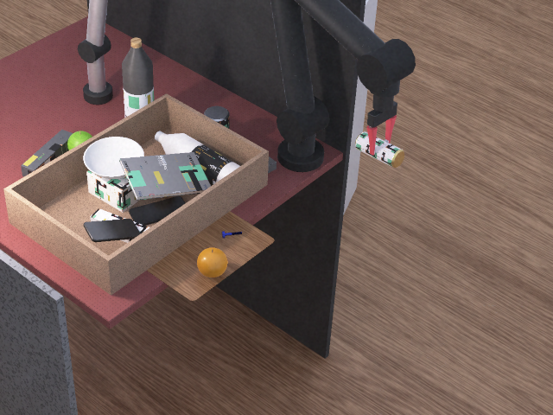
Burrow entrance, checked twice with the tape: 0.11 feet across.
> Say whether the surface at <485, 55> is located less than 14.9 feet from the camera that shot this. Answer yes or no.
No
